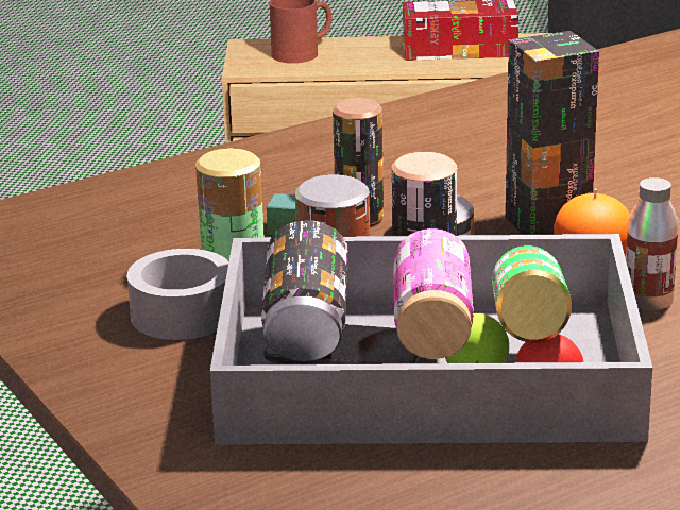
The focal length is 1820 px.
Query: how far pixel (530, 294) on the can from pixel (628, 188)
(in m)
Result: 0.5
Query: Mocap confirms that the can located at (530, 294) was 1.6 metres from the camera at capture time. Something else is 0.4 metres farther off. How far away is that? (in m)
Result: 2
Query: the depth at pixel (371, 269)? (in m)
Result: 1.81
